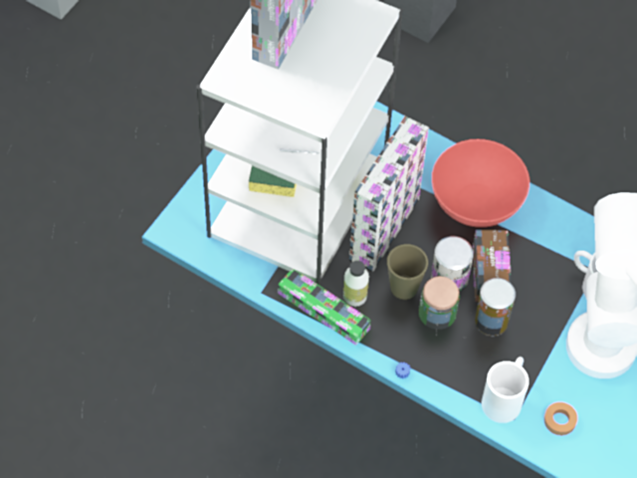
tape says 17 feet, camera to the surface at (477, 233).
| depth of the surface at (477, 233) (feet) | 17 |
